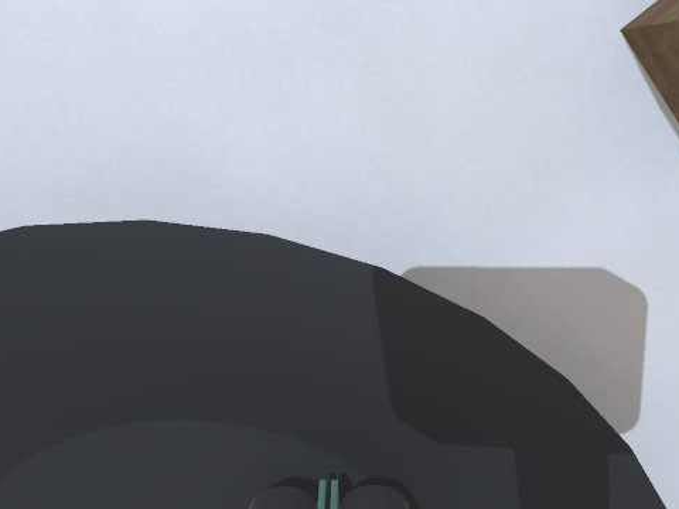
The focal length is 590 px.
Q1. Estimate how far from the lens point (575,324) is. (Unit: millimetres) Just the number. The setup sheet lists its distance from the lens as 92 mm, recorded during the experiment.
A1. 92

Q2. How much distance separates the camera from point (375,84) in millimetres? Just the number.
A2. 82

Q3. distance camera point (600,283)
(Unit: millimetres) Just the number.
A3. 90

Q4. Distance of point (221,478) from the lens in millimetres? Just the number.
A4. 98

